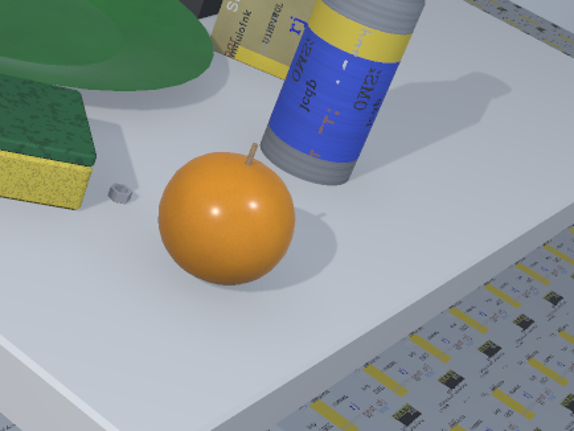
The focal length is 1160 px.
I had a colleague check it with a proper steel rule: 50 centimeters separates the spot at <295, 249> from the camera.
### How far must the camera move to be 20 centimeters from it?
30 centimeters

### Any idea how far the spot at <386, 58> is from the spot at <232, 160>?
around 13.4 centimeters

